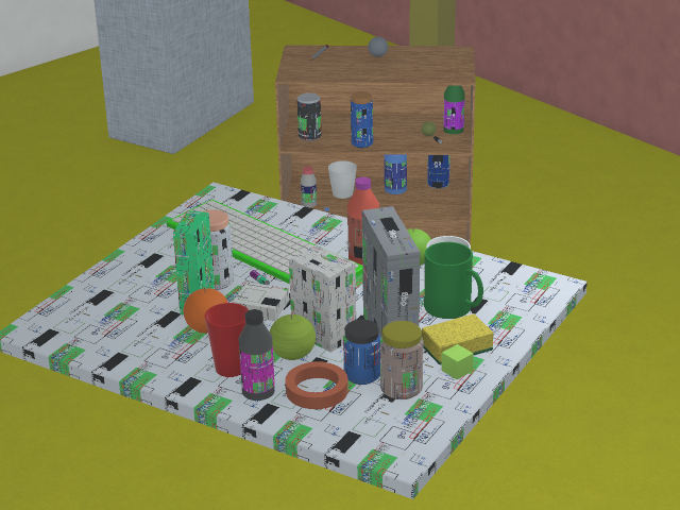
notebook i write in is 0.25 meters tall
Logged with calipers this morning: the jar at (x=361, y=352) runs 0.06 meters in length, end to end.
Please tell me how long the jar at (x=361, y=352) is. 0.06 meters
